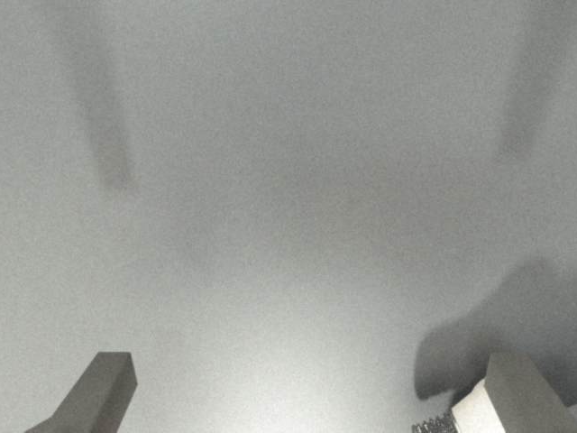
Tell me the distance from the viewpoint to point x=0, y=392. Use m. 0.148
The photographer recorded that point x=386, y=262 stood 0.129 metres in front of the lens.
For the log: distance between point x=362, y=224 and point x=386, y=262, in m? 0.014
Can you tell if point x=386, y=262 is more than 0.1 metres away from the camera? Yes
